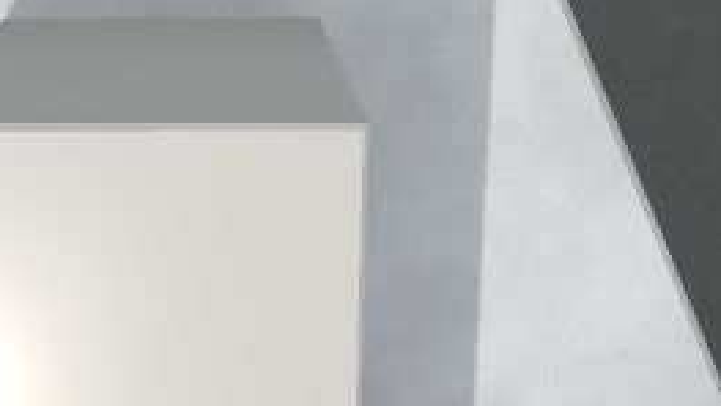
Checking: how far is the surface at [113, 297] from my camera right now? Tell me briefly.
The depth of the surface at [113, 297] is 155 mm.
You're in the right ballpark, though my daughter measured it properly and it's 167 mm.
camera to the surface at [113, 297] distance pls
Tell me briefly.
Relative to the camera, the surface at [113, 297] sits at a depth of 167 mm.
